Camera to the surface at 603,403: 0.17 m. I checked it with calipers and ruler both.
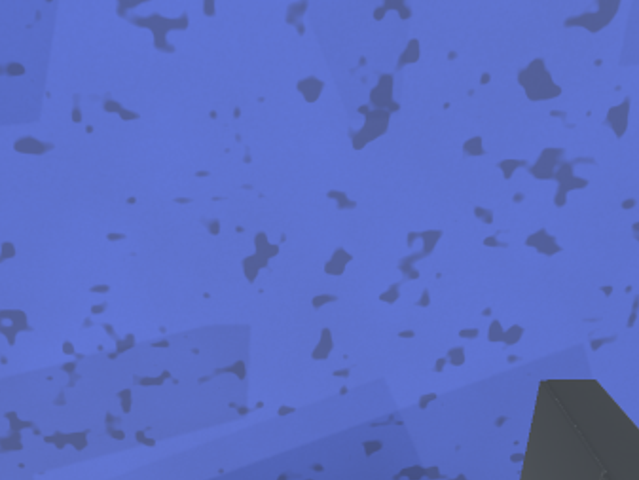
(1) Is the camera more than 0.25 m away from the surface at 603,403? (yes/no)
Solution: No
